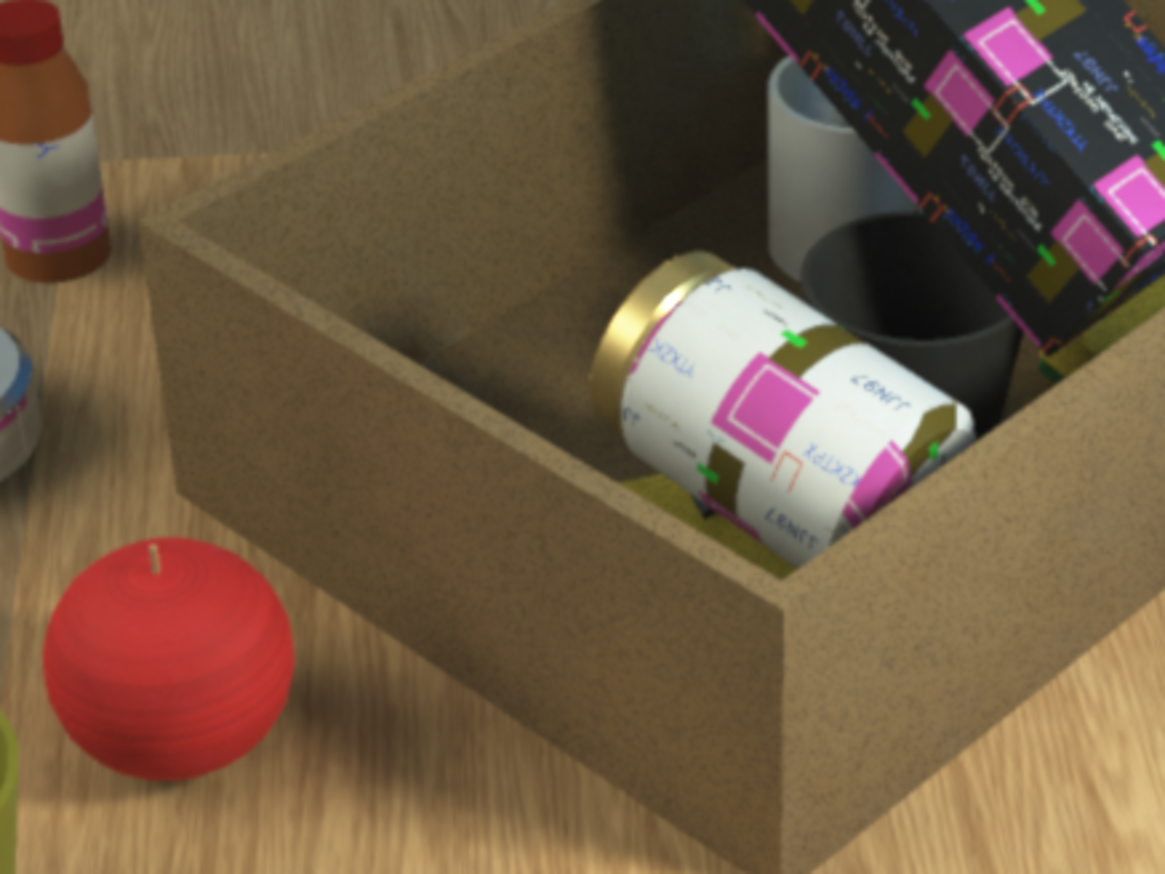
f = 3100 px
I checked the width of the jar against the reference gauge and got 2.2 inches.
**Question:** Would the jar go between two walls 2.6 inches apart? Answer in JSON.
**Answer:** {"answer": true}

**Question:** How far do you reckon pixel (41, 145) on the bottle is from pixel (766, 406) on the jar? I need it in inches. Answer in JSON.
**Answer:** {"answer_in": 11.1}

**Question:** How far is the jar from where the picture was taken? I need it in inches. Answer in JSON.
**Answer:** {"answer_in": 30.2}

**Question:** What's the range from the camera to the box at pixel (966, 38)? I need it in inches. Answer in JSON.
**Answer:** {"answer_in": 31.4}

